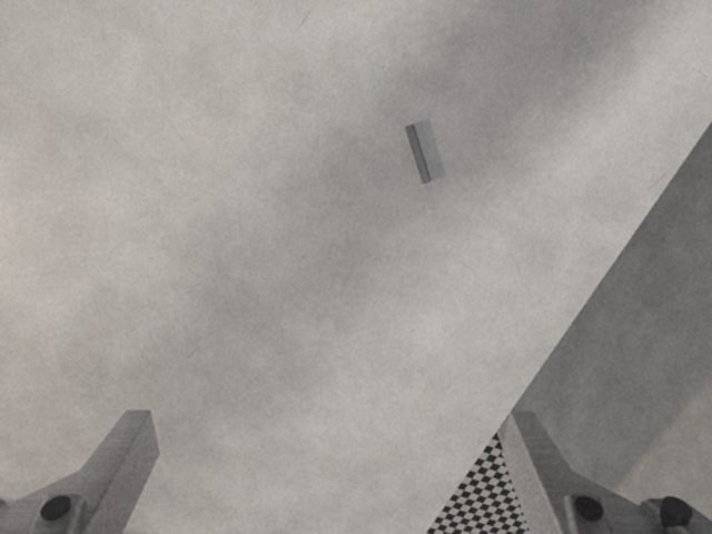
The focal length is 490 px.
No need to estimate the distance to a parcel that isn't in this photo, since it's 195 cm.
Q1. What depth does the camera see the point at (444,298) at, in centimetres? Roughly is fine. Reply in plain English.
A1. Seen from the camera, the point at (444,298) lies at a depth of 42 cm.

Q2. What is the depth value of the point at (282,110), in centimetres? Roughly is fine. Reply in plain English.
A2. Along the camera's viewing axis, the point at (282,110) is 36 cm out.

